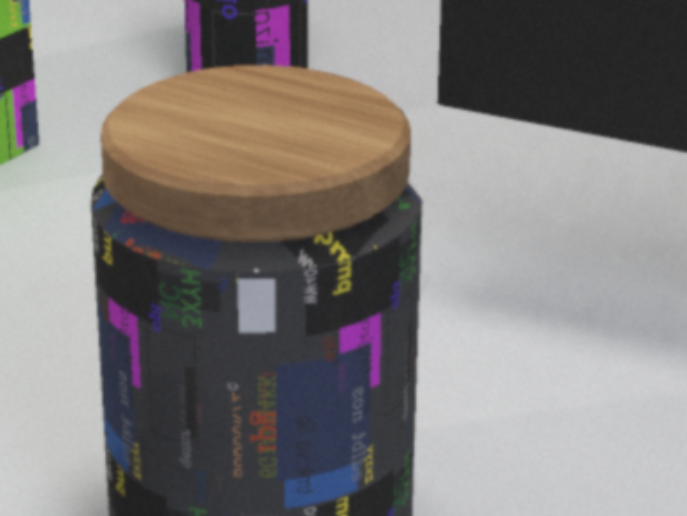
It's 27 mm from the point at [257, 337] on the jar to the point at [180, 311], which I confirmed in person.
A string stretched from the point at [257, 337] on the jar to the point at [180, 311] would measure 27 mm.
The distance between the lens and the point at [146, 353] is 622 mm.
